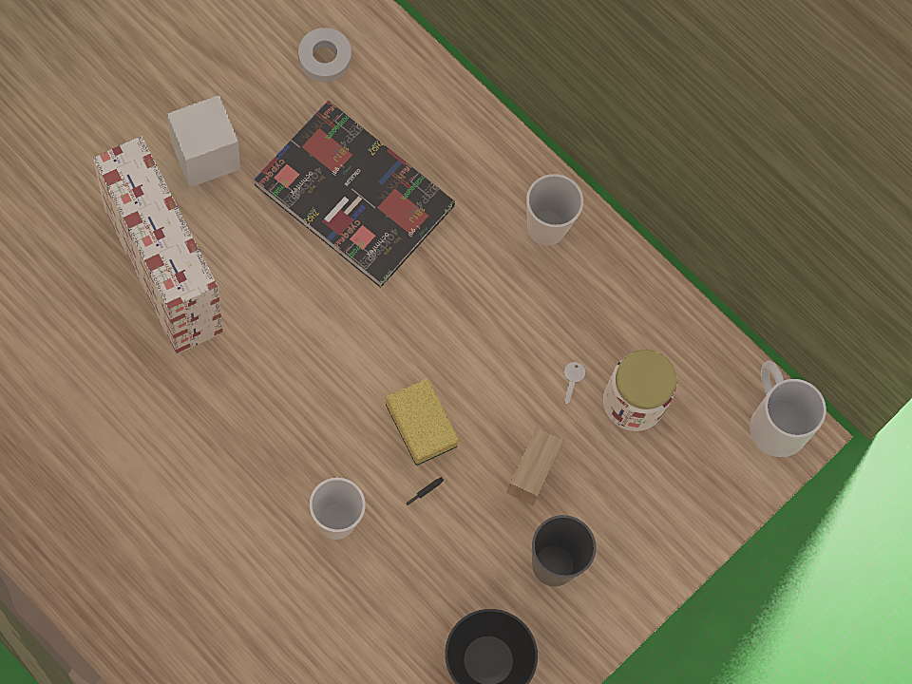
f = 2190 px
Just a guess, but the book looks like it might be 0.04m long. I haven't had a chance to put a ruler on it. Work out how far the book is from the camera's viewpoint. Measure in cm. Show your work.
Real size ≈ 21.1 cm
Edge pixels: (290, 140), (418, 245)
Size in pixels = sqrt((418 - 290)^2 + (245 - 140)^2) = 166 px
Distance from the camera = focal length * real size / size in pixels = 2190 * 21.1 / 166 = 278.4 cm
